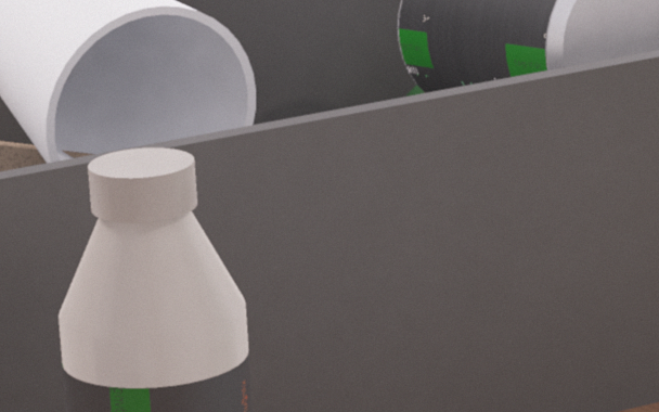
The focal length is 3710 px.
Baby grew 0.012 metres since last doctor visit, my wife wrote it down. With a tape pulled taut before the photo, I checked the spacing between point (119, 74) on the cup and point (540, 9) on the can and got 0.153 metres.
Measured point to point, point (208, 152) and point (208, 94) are 0.117 metres apart.
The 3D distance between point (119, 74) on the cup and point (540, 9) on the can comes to 0.153 metres.
